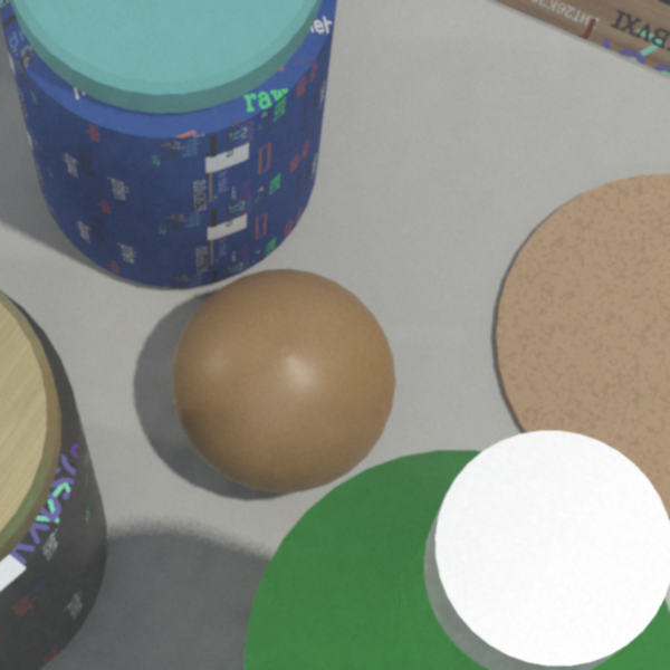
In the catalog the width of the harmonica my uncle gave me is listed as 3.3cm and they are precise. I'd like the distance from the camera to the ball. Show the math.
True size ≈ 5.6 cm
Edges: (204, 302), (362, 460)
Size in the image = √((362 - 204)² + (460 - 302)²) = 223 px
Focal length ≈ 2260 px
Depth = focal length × true size / size in the image = 2260 × 5.6 / 223 = 56.8 cm
